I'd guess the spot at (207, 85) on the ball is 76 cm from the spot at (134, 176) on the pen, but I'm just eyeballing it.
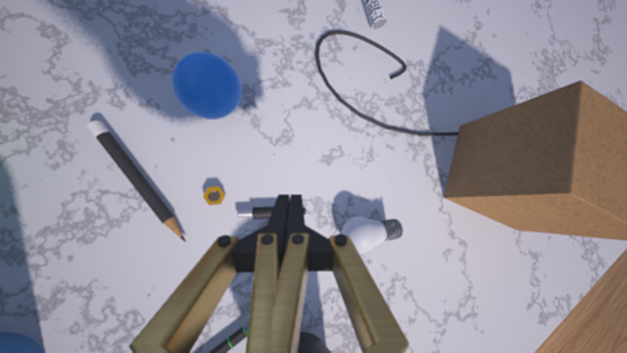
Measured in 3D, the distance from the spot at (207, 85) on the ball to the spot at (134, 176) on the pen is 8 cm.
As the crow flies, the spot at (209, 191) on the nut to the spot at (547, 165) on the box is 23 cm.
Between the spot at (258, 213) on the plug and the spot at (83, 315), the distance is 12 cm.
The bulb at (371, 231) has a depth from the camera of 17 cm.
